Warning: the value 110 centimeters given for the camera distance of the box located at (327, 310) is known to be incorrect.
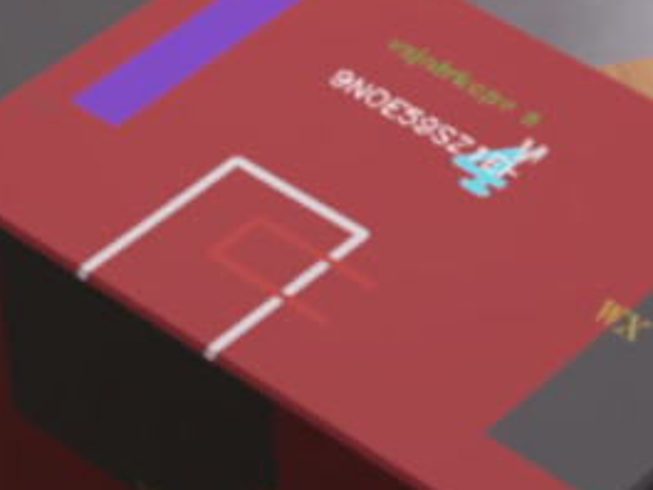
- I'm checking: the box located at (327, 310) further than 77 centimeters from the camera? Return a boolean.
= False
